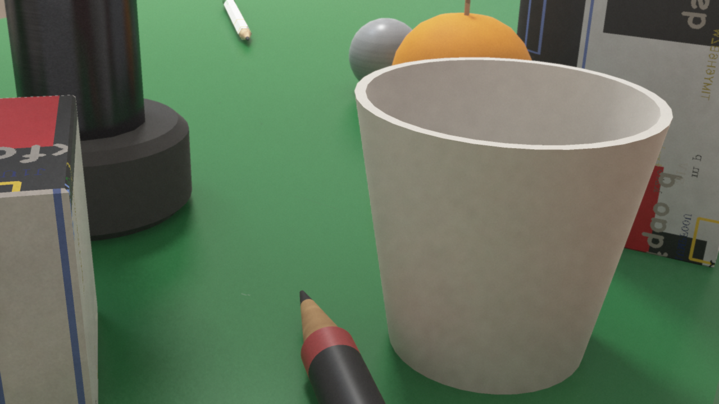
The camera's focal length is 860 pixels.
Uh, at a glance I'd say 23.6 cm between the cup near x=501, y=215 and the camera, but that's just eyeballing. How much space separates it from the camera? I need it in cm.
20.9
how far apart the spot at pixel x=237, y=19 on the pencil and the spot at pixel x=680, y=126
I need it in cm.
40.8
